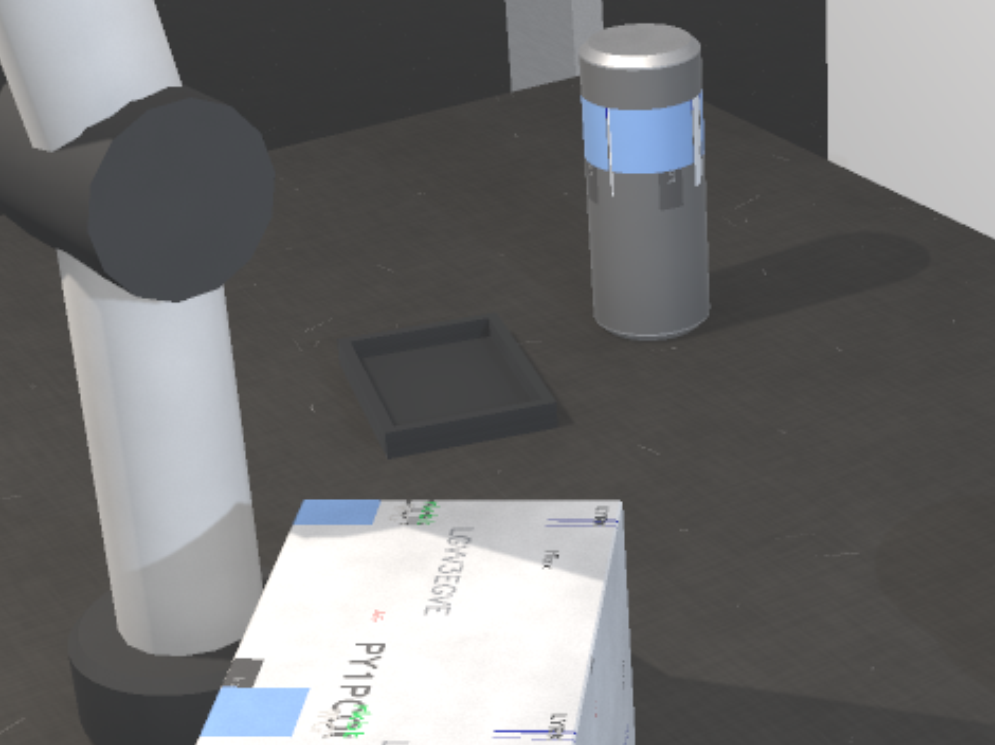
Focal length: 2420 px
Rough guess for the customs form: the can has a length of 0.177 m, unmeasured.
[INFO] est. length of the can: 0.14 m
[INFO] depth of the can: 1.053 m
